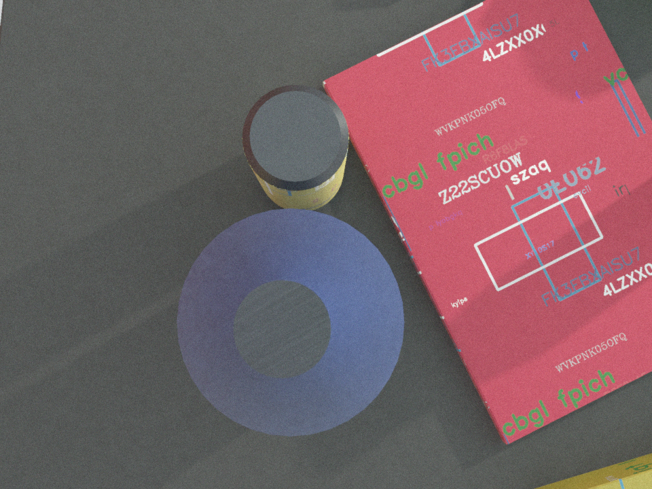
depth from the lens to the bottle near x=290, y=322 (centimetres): 29.8
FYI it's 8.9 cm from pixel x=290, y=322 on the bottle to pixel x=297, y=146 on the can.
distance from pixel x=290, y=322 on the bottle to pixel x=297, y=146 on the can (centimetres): 8.9
